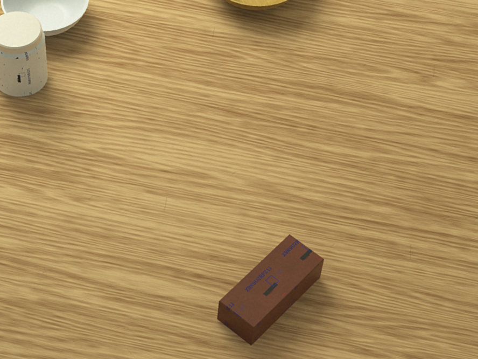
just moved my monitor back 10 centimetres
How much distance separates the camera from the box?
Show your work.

True span: about 7.3 cm
Edges: (252, 270), (289, 307)
Span in pixels = sqrt((289 - 252)^2 + (307 - 270)^2) = 52 px
Focal length: about 1240 px
Distance = focal length * true span / span in pixels = 1240 * 7.3 / 52 = 174.1 cm
